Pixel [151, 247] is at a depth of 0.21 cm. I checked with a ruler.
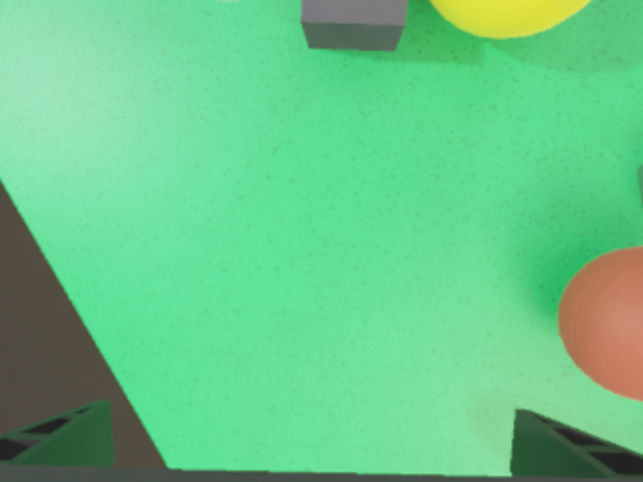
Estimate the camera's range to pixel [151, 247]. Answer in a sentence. About 0.213 m, going by the photo. Is 0.21 cm a typo?
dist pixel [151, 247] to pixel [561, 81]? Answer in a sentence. The distance is about 0.186 m.
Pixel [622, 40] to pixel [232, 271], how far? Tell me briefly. Looks like 0.183 m.
